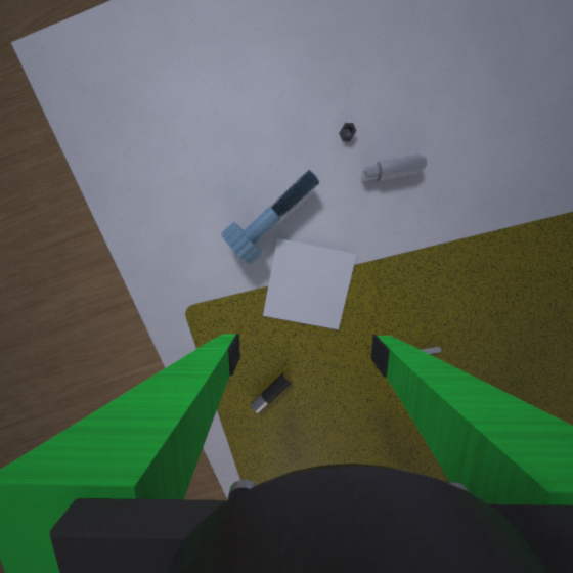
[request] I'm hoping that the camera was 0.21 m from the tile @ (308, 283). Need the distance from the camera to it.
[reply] about 0.239 m
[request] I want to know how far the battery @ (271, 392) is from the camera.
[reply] about 0.247 m
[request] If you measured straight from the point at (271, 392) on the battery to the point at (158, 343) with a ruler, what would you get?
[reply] about 0.132 m
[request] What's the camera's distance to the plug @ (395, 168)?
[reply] about 0.207 m
